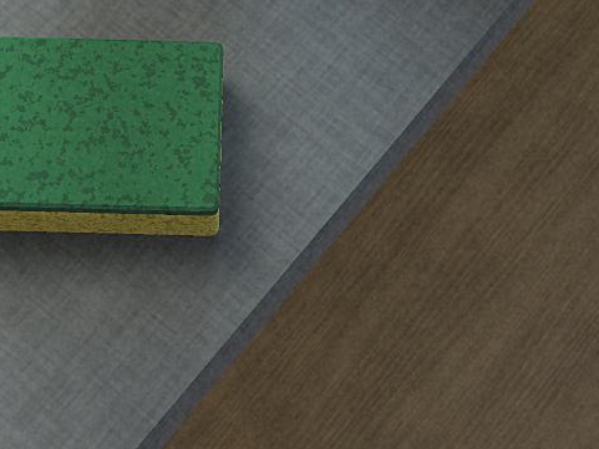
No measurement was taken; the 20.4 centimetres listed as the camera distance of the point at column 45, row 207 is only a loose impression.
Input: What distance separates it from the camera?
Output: 48.2 centimetres.
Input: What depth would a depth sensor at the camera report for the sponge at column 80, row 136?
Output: 48.9 centimetres.
